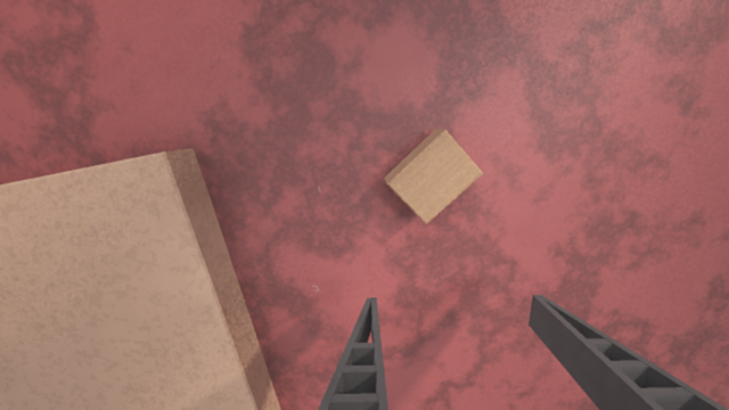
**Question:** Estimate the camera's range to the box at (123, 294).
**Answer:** 4.8 in or so.

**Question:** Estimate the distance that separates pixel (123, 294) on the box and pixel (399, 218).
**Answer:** Roughly 4.7 in.

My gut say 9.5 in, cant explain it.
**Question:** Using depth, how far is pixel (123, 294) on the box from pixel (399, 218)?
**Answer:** My estimate is 4.7 in.

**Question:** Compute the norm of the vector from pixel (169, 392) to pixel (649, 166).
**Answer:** The distance is about 9.4 in.

